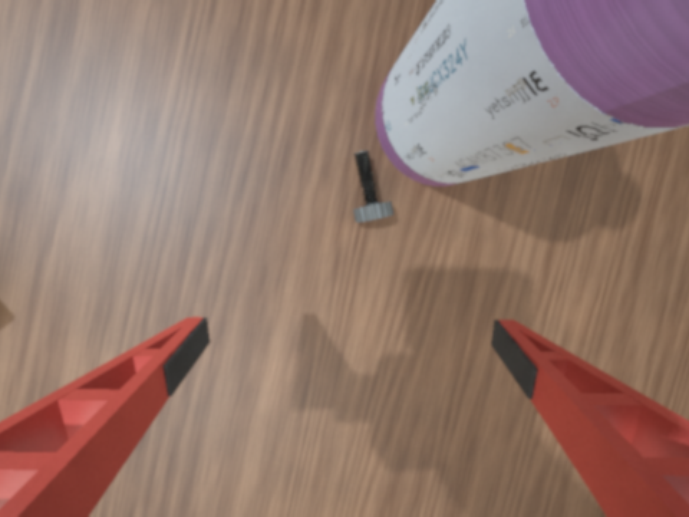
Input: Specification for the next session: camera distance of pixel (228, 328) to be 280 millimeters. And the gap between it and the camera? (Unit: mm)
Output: 182 millimeters.
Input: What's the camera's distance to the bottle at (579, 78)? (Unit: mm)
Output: 71 millimeters.
